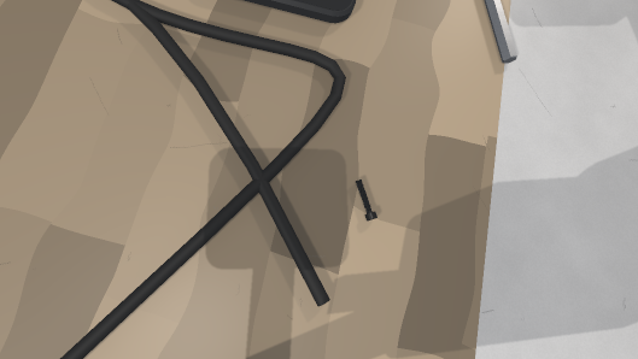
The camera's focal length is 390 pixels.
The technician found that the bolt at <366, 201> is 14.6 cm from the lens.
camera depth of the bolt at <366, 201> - 14.6 cm
